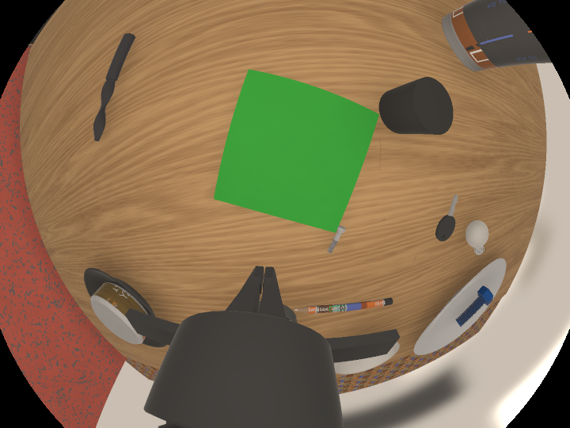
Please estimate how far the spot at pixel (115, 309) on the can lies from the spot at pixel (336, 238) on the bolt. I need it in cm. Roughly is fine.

23

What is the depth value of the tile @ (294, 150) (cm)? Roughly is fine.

11

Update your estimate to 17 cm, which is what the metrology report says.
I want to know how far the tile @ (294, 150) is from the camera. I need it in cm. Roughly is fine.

17

